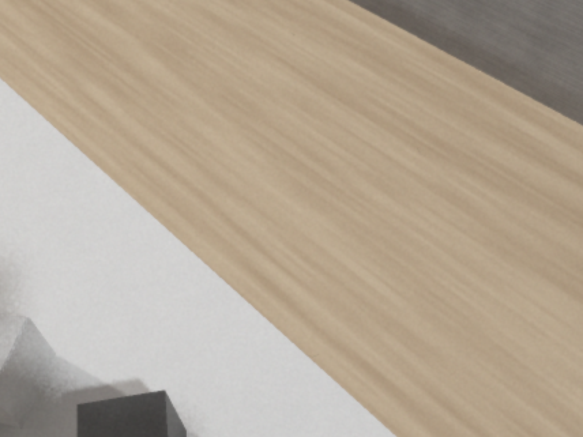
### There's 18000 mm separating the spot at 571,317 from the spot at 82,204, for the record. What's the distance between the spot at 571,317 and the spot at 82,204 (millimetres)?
About 241 mm, going by the photo. Is 18000 mm a typo?

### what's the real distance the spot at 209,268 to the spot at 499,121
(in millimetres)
167 mm

